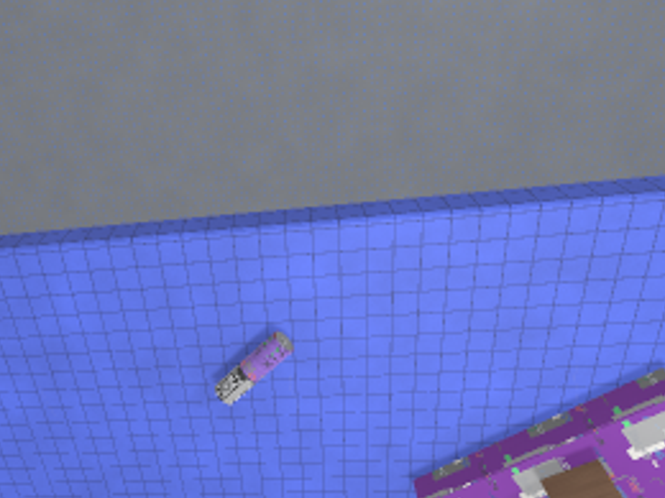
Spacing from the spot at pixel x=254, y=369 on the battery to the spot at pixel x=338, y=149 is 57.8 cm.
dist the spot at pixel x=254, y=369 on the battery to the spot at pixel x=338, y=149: 57.8 cm
